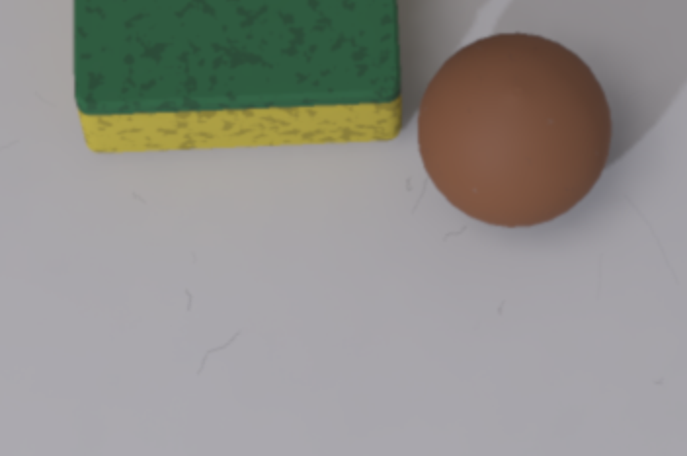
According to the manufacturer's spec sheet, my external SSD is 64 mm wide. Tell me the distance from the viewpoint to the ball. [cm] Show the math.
Actual span ≈ 3.9 cm
Edge pixels: (445, 197), (582, 61)
Apparent span = √((582 − 445)² + (197 − 61)²) = 193 px
Focal length ≈ 3440 px
Depth = focal length × actual span / apparent span = 3440 × 3.9 / 193 = 69.5 cm
